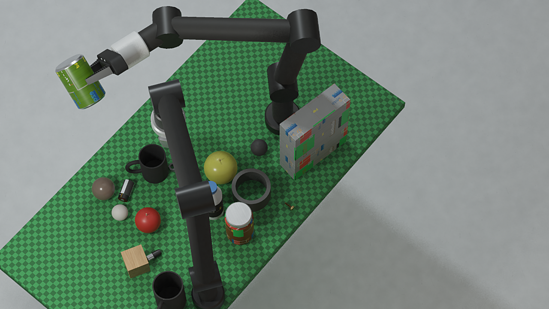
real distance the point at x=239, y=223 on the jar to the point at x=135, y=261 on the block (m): 0.26
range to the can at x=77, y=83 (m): 2.87
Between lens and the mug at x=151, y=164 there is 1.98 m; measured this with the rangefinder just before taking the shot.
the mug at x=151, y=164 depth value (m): 1.98
